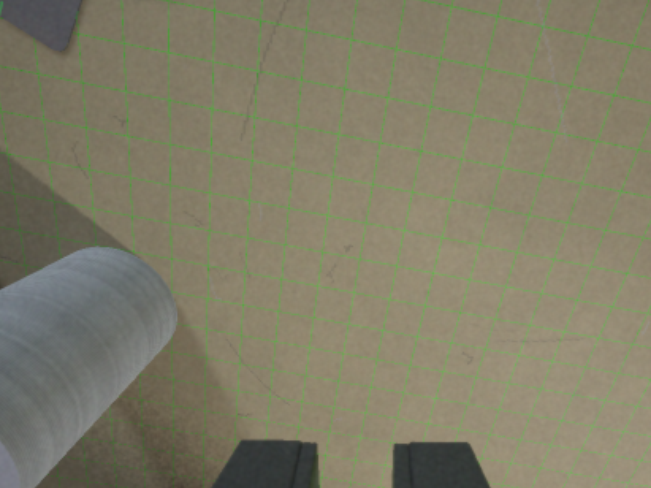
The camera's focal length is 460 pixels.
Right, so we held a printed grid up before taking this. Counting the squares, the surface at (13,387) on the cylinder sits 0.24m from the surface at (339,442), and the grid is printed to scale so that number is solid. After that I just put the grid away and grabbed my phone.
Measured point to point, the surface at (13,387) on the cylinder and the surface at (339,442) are 0.24m apart.
